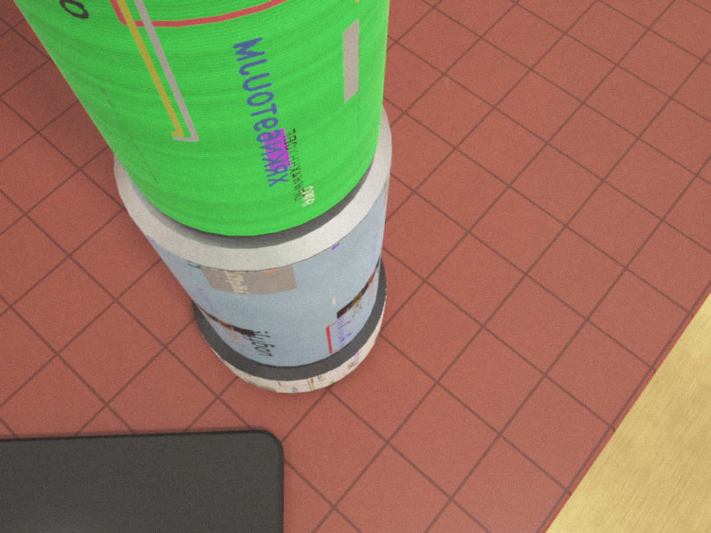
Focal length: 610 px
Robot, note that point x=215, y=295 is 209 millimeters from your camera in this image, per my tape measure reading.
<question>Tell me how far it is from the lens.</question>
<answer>209 millimeters</answer>
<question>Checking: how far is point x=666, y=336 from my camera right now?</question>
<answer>354 millimeters</answer>
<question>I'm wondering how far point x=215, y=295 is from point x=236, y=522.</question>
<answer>154 millimeters</answer>
